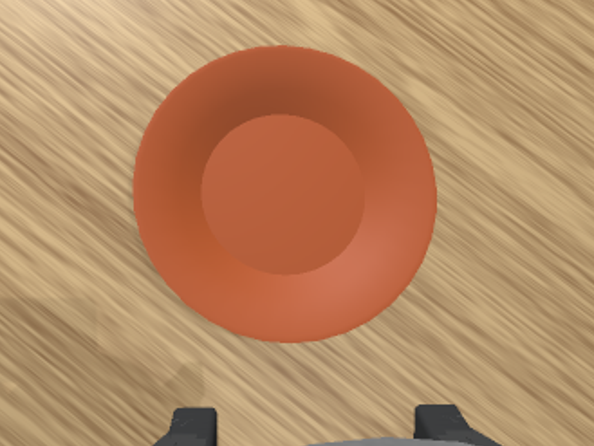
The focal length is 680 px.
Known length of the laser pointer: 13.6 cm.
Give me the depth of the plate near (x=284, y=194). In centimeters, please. 35.8
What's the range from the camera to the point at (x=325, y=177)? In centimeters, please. 36.3
